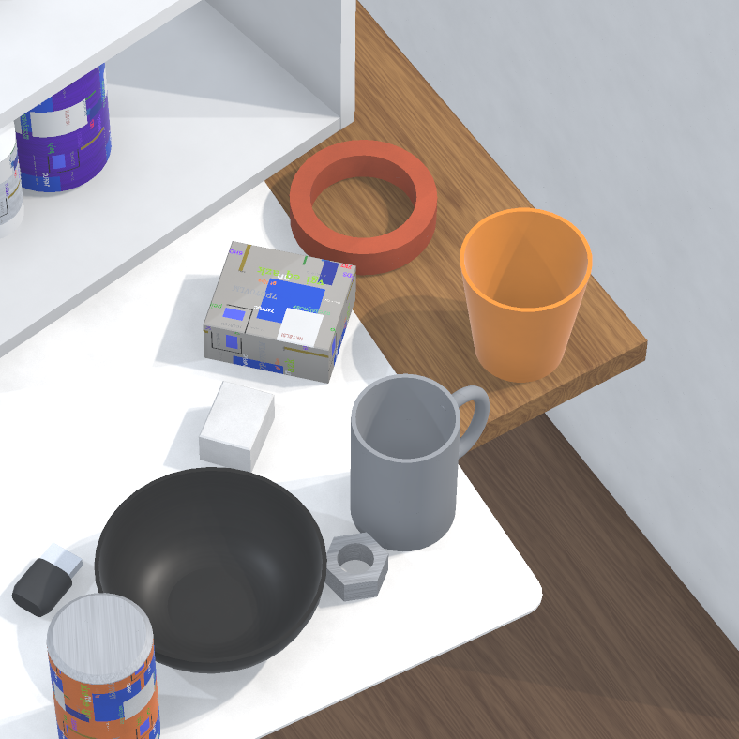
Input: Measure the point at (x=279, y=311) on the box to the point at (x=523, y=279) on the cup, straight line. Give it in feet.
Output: Roughly 0.6 ft
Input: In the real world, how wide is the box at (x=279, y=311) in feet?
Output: Roughly 0.3 ft
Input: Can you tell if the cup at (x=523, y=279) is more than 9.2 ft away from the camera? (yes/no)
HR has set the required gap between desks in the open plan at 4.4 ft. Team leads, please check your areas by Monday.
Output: No
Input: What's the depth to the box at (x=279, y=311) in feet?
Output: Roughly 7.6 ft
